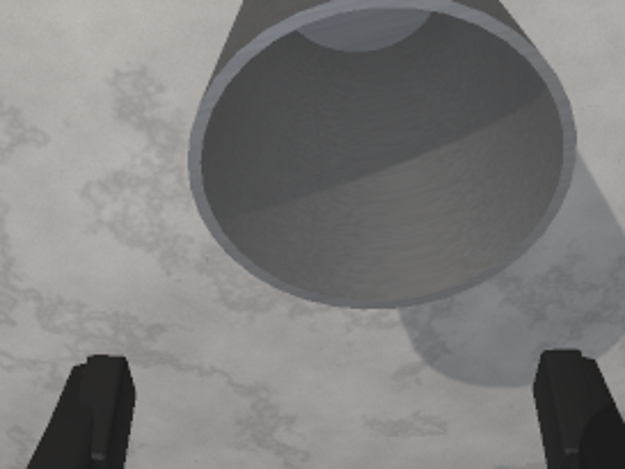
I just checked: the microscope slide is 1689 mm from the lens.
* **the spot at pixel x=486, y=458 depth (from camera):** 459 mm
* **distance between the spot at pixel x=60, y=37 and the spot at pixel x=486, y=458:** 313 mm
